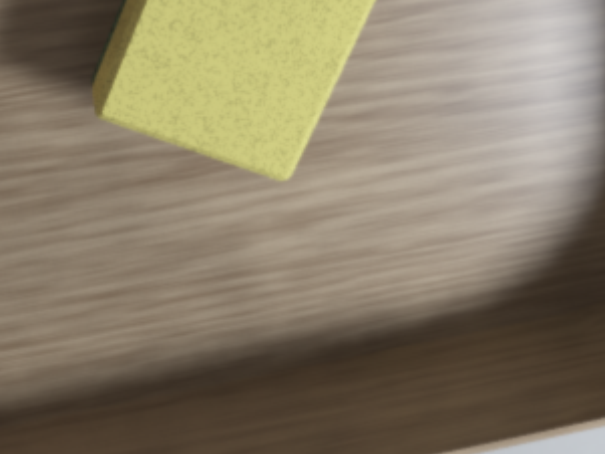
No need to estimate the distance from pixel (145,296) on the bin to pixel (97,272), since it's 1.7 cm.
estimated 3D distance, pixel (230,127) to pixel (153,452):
10.4 cm.
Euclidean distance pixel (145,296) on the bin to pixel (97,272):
1.7 cm.
